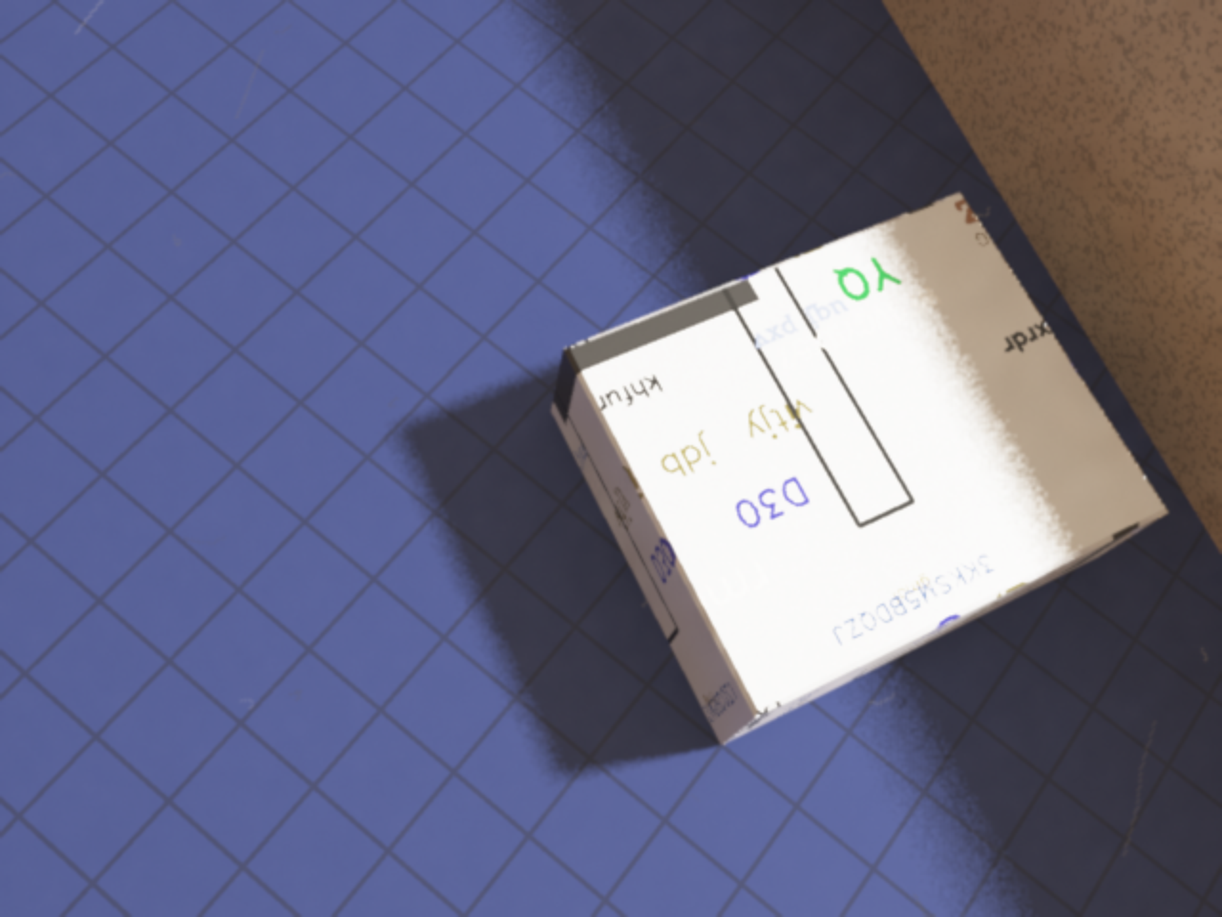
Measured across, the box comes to 0.083 meters.
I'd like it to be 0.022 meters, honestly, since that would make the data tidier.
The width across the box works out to 0.083 meters.
